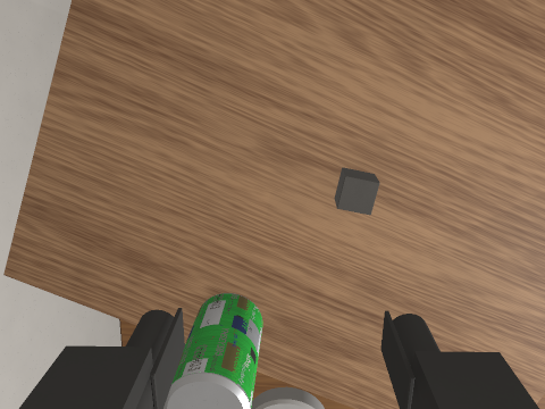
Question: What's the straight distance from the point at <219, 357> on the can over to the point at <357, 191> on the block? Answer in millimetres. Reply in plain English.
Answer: Approximately 171 mm.

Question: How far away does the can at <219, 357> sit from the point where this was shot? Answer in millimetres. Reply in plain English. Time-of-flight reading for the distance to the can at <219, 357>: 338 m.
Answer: It looks closer to 338 mm, so I'd double-check that 338 m.

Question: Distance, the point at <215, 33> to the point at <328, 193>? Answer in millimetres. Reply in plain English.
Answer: I'd say 166 mm.

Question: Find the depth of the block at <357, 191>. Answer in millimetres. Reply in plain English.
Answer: Roughly 361 mm from the viewpoint.

